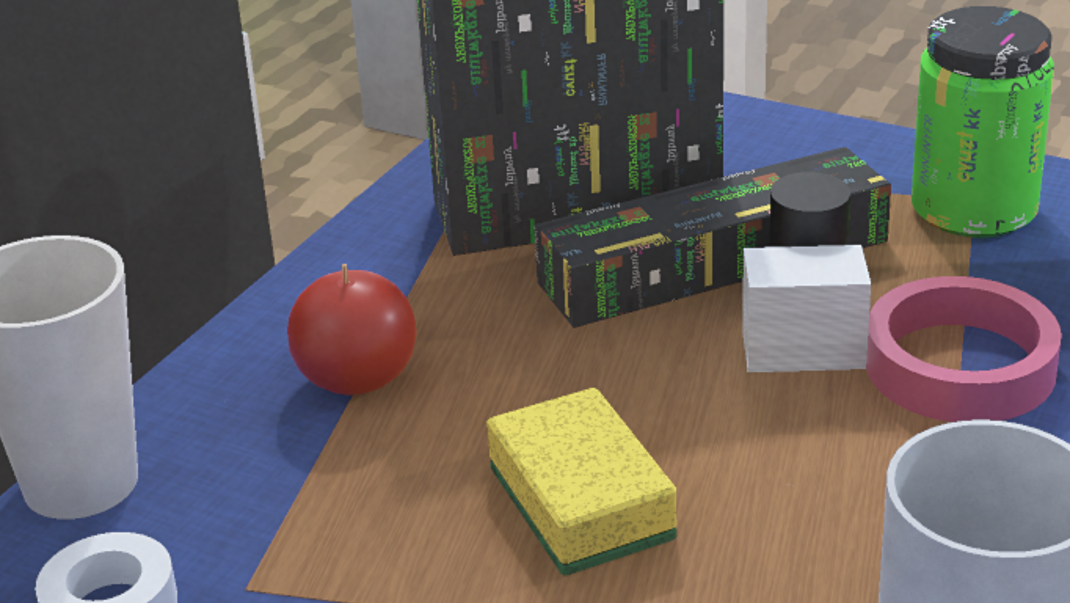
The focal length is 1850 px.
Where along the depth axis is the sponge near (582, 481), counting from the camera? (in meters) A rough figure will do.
~0.82 m

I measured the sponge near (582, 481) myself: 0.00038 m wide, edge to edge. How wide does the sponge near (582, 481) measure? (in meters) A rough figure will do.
I think there's been a mix-up: it looks like 0.06 m, not 0.00038 m.

